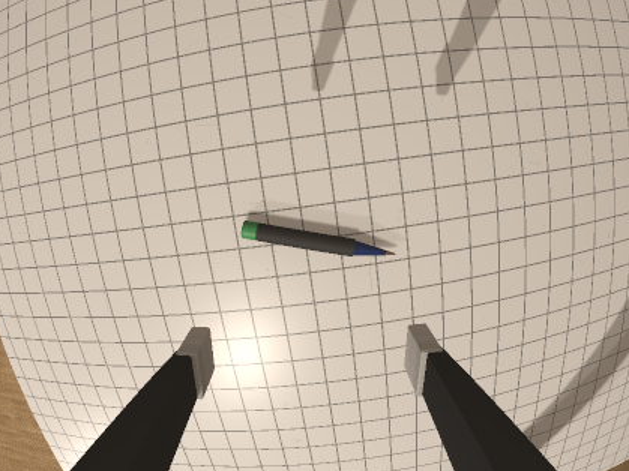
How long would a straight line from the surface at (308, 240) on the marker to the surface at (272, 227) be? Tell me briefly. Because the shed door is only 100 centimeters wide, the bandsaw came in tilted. It's about 2.7 centimeters.
